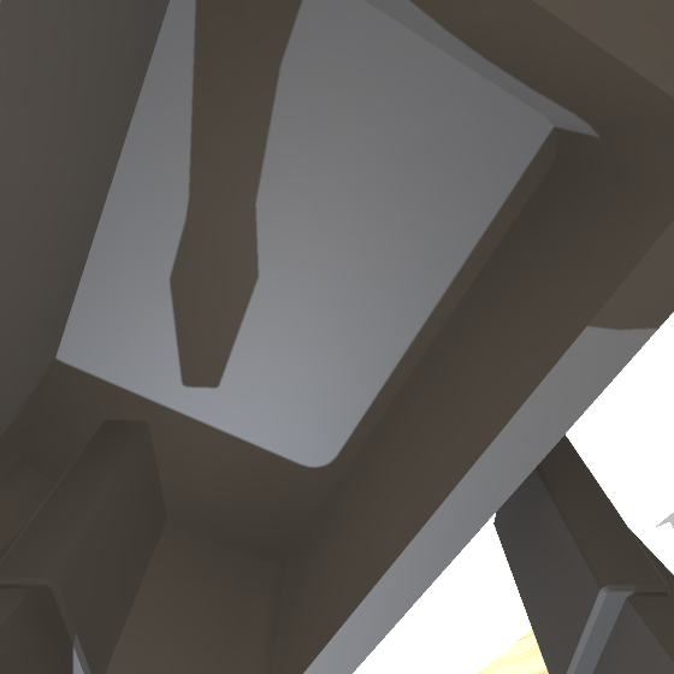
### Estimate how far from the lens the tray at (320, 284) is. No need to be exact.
~0.09 meters

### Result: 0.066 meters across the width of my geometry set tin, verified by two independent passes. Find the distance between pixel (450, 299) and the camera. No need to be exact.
~0.09 meters

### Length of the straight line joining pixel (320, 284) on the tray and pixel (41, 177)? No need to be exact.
~0.05 meters

